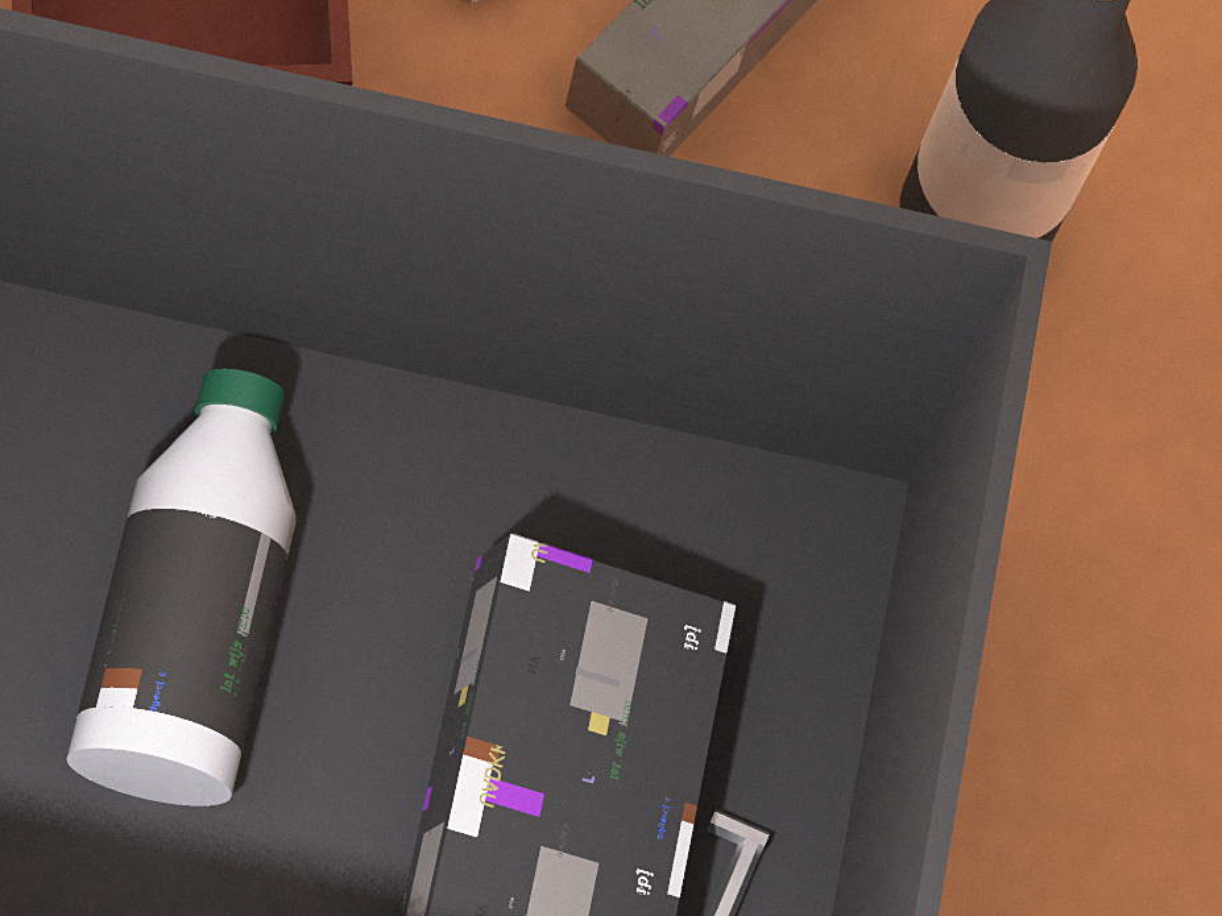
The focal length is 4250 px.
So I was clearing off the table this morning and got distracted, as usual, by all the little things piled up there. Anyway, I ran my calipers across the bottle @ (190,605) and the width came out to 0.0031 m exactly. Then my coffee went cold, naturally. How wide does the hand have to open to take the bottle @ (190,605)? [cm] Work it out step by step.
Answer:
0.0031 m can't be right, so I'll go by the picture.
Distance ≈ 147.5 cm
Edge pixels: (114, 565), (276, 604)
Size in pixels = √((276 - 114)² + (604 - 565)²) = 167 px
Real size = distance × size in pixels / focal length = 147.5 × 167 / 4250 = 5.8 cm
